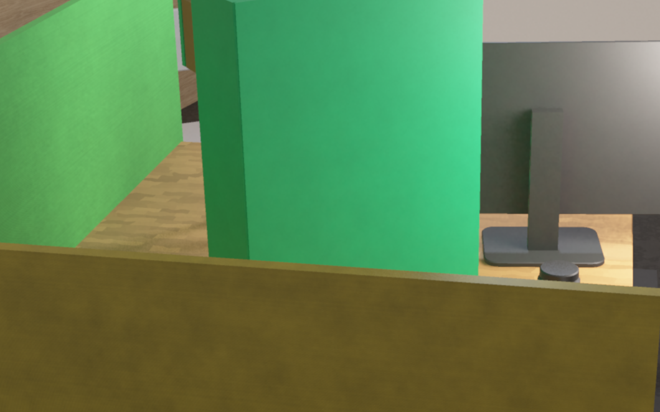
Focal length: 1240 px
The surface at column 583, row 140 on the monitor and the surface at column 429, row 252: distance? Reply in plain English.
Approximately 0.41 m.
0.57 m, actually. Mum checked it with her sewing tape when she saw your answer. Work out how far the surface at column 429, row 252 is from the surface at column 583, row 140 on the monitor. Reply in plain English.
Straight line: 0.57 m.
